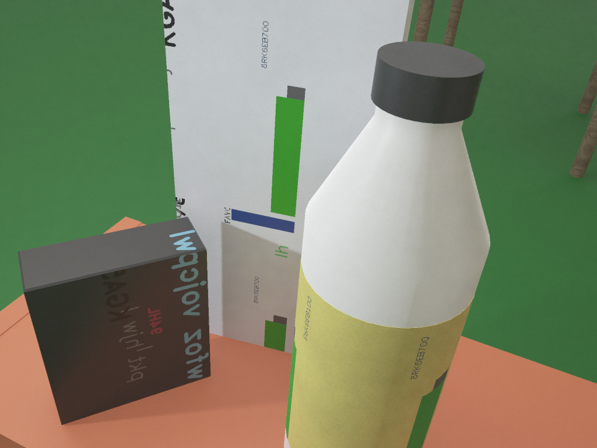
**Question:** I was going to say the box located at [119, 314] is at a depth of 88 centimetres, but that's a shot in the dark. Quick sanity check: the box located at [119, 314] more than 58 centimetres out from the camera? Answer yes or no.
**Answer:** No.

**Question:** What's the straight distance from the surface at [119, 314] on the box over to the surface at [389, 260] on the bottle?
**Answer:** 13 centimetres.

